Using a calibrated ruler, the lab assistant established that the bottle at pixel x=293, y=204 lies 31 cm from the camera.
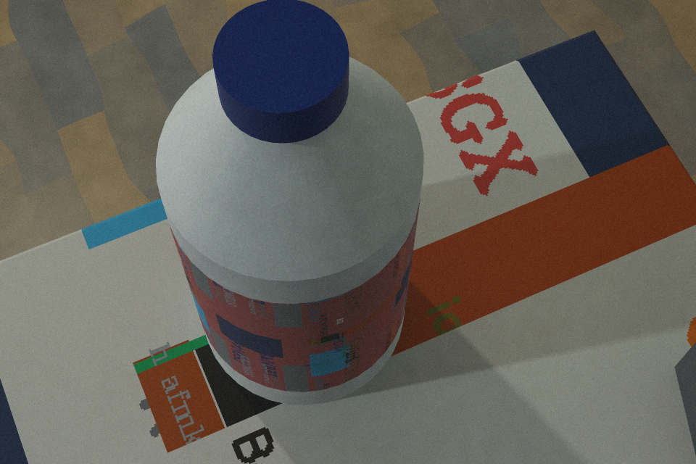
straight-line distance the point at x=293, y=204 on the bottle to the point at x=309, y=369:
10.3 cm
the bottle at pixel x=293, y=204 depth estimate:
31 cm
